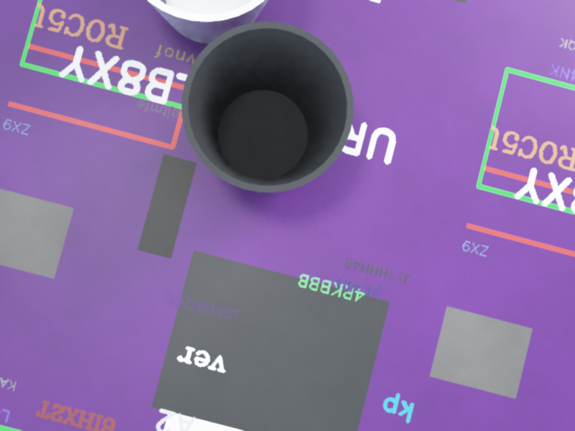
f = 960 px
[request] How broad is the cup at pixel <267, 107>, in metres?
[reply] ~0.076 m
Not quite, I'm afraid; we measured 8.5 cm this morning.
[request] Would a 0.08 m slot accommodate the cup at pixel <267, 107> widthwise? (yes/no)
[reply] no
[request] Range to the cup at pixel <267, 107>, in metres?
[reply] ~0.567 m
